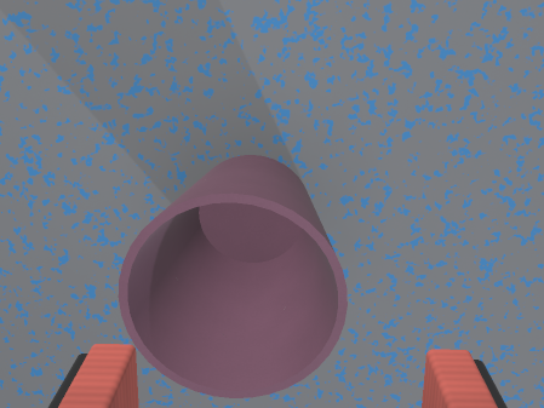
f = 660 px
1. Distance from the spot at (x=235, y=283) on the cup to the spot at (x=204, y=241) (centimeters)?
Looks like 2.4 centimeters.
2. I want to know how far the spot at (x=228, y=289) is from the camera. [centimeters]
Around 27.8 centimeters.
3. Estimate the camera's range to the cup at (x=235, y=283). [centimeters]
Looks like 28.3 centimeters.
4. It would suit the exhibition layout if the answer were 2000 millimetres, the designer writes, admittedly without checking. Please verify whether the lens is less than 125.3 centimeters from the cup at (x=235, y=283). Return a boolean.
True
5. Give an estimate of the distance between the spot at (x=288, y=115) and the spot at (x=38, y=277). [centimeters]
It comes to 14 centimeters.
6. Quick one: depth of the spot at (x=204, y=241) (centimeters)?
It's 29.2 centimeters away.
